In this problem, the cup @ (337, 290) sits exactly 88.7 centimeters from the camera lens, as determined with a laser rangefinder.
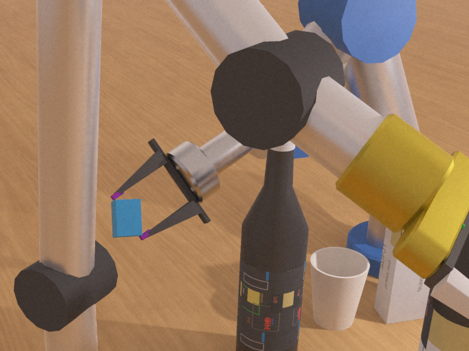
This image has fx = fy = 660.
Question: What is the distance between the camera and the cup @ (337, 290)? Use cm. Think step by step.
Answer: Depth = 88.7 cm (as stated)
No estimate is needed, so the answer is 88.7 cm.
